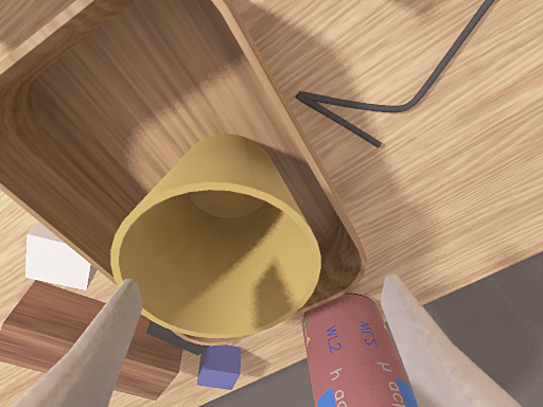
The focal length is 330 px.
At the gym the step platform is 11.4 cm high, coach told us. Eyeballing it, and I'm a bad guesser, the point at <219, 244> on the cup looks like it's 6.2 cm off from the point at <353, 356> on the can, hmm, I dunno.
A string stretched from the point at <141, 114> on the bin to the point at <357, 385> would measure 20.3 cm.
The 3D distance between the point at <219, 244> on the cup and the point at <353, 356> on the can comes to 11.6 cm.
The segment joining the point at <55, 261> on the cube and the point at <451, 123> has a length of 24.5 cm.
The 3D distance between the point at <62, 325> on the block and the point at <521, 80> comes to 32.6 cm.
